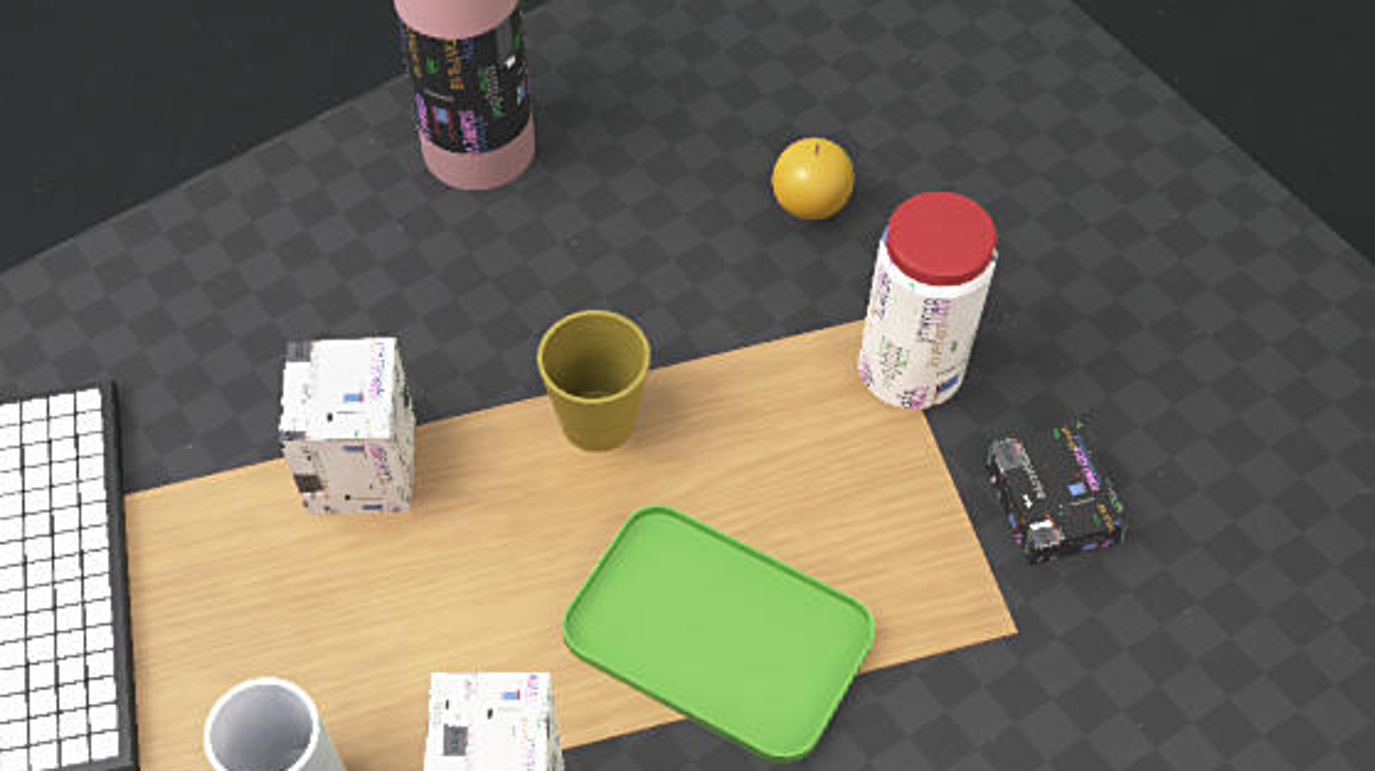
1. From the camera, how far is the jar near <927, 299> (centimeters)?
101.3 cm
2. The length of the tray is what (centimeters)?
18.4 cm
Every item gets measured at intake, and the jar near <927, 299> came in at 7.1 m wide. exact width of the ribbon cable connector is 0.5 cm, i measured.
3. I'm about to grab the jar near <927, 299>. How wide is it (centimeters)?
It looks closer to 7.1 cm, so I'd double-check that 7.1 m.
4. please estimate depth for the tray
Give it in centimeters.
104.9 cm
